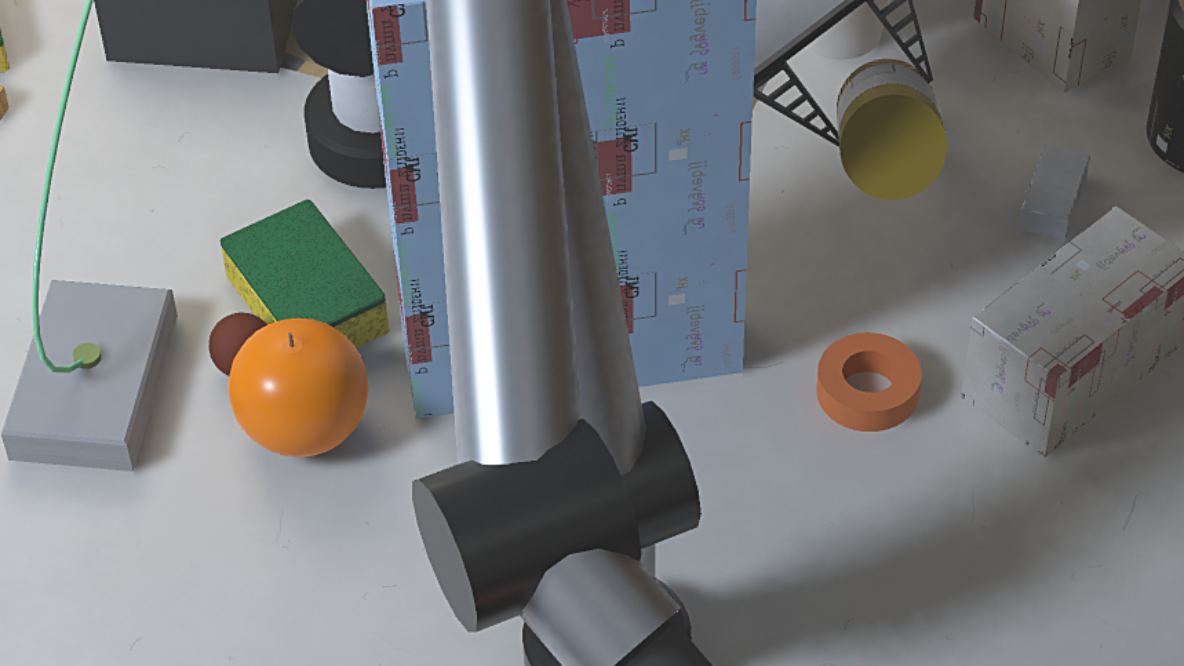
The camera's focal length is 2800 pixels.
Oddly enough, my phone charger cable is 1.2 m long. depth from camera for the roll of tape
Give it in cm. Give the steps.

True span: about 6.0 cm
Endpoints: (818, 381), (920, 381)
Span in the image = 920 - 818 = 102 px
Distance from the camera = focal length * true span / span in the image = 2800 * 6.0 / 102 = 164.7 cm
